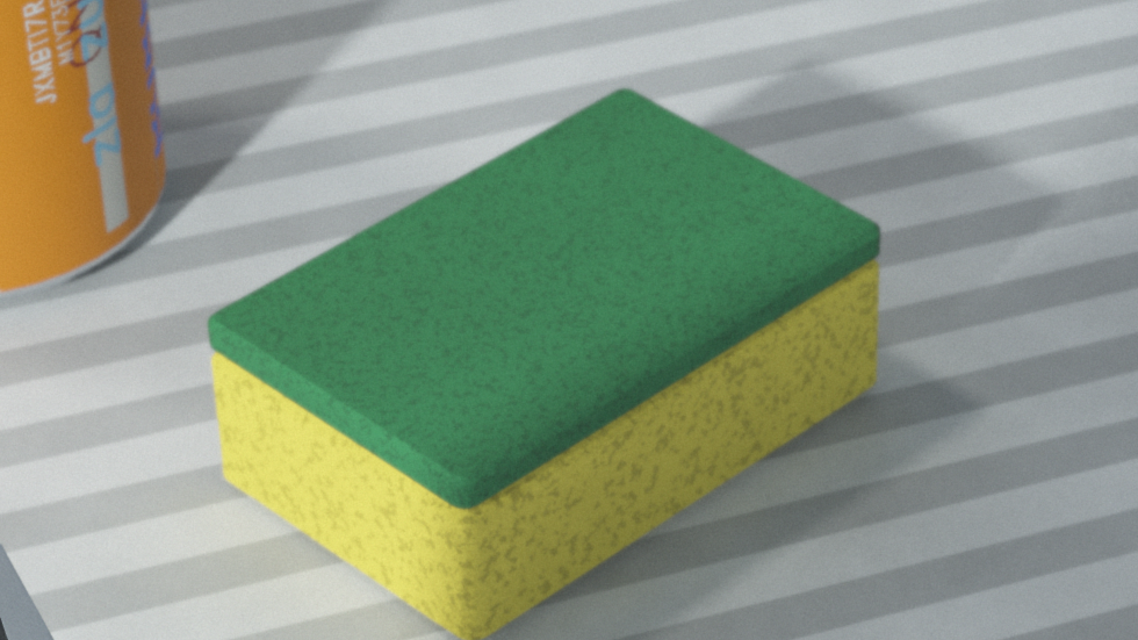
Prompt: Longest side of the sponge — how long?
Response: About 9.6 centimetres.

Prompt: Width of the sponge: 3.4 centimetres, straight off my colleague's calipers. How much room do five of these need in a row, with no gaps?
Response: 17 centimetres.

